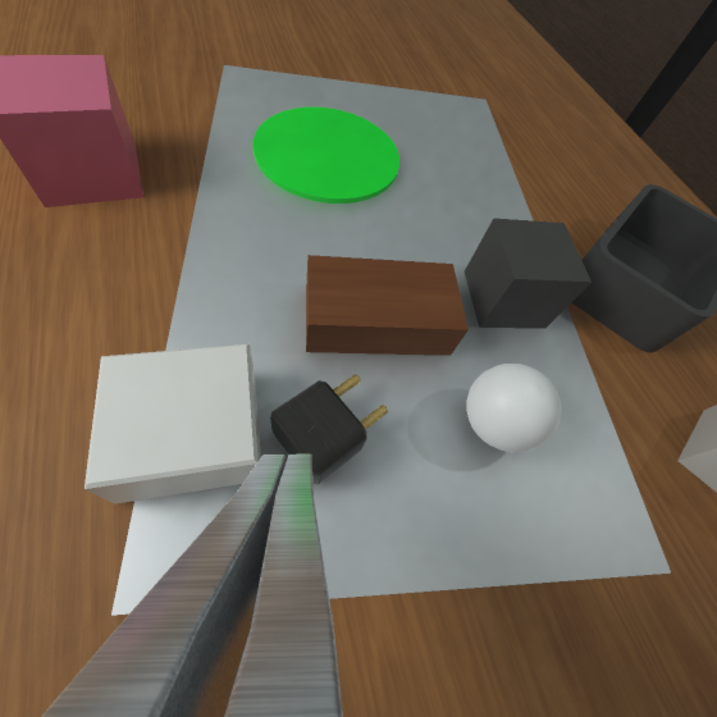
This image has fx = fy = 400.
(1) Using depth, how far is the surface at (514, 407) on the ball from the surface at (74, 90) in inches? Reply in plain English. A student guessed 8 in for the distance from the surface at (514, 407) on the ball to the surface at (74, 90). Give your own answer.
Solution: In the real scene, the surface at (514, 407) on the ball and the surface at (74, 90) are separated by 10.1 in, point to point.
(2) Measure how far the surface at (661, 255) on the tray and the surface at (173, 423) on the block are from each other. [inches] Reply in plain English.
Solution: Going straight from the surface at (661, 255) on the tray to the surface at (173, 423) on the block covers 12.8 in.
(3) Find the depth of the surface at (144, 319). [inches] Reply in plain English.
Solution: Relative to the camera, the surface at (144, 319) sits at a depth of 7.8 in.
